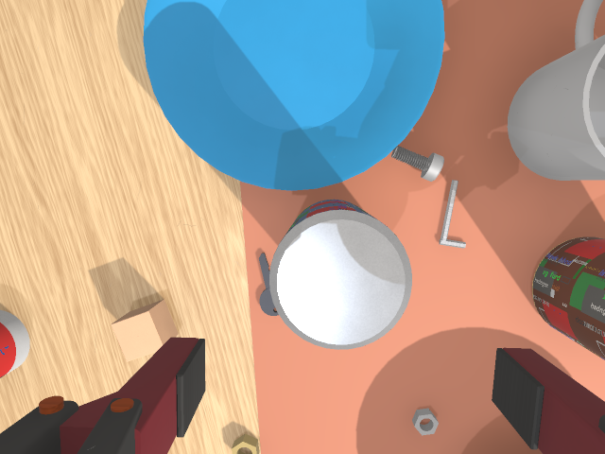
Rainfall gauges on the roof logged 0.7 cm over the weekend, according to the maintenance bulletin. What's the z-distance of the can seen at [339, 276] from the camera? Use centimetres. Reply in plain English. It's 18.4 cm away.
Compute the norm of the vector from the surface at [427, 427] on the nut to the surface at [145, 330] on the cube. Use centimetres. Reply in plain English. 22.5 cm or so.
